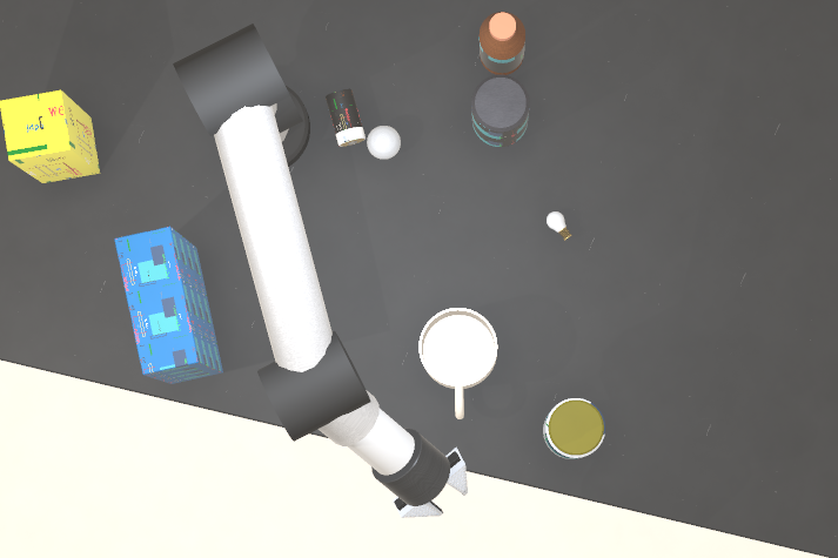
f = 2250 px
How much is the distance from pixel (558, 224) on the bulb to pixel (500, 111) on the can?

0.17 m

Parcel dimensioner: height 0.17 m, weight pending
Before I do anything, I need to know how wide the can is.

0.06 m

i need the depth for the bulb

2.63 m

